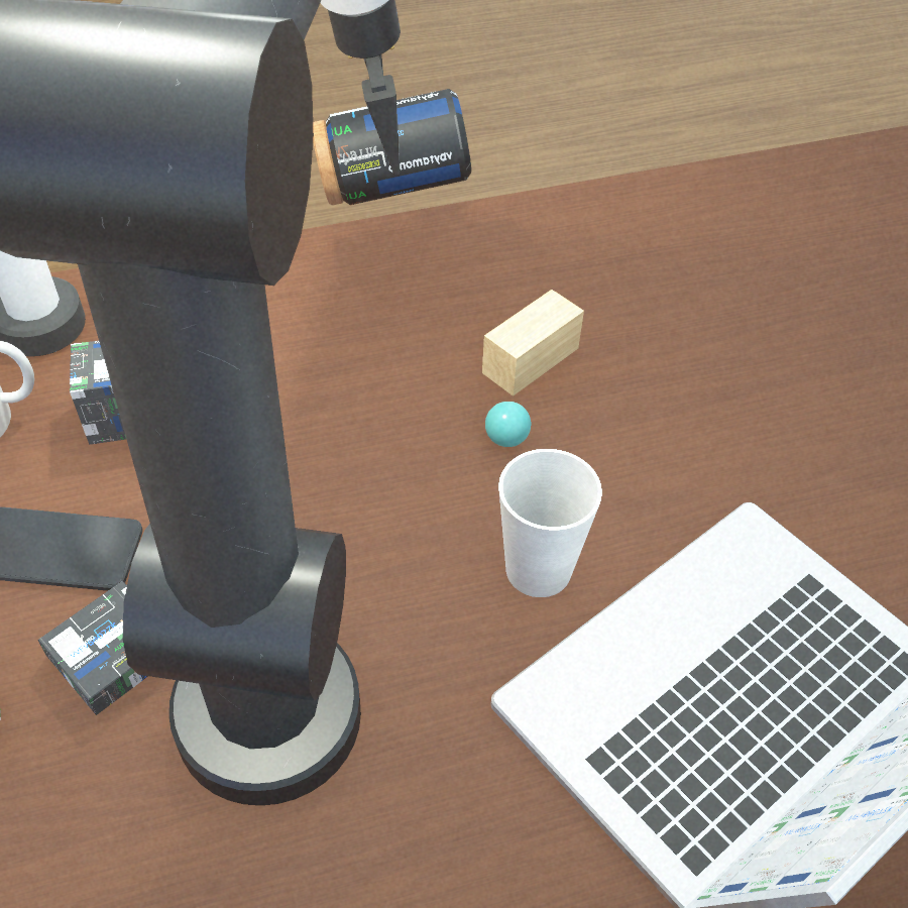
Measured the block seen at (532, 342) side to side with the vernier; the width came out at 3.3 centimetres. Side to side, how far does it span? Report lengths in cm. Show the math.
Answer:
Actual size = 3.3 cm (as stated)
No estimate is needed, so the answer is 3.3 cm.
